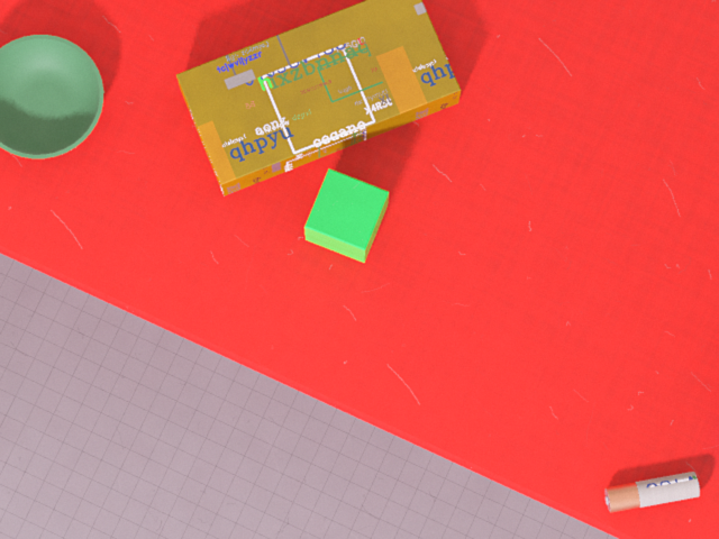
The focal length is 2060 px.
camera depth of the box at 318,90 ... 1.5 m
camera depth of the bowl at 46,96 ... 1.53 m
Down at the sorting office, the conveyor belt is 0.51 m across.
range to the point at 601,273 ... 1.51 m
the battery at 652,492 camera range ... 1.46 m
